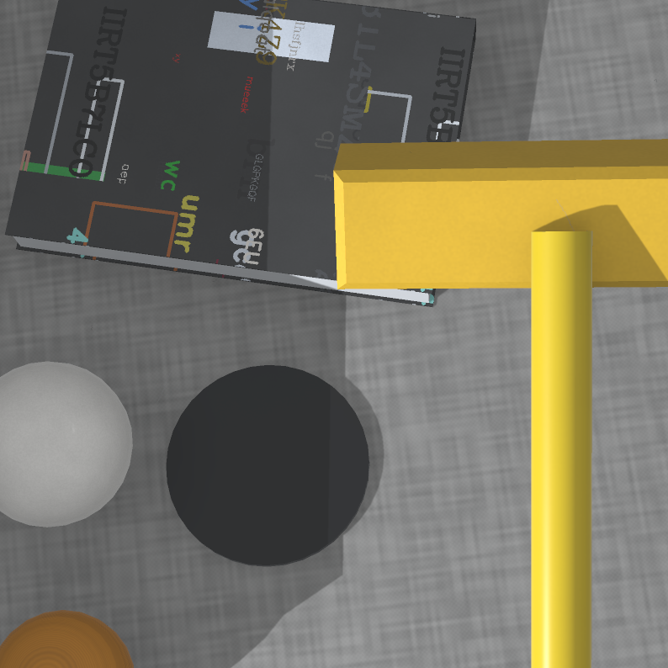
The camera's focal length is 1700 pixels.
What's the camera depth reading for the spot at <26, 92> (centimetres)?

83.5 cm.

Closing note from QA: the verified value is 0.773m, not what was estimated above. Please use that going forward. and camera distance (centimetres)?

77.3 cm.

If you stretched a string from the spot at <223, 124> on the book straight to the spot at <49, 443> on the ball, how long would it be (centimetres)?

16.8 cm.

